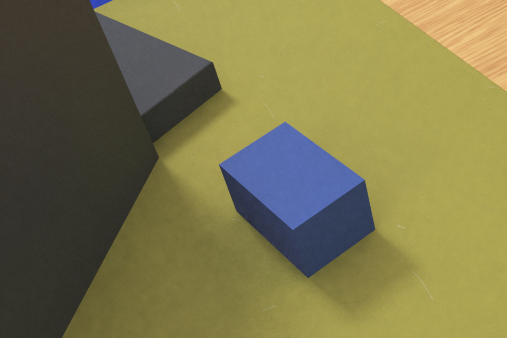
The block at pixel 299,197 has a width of 8.3 cm.
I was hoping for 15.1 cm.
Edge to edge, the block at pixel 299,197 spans 8.3 cm.
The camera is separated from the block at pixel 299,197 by 42 cm.
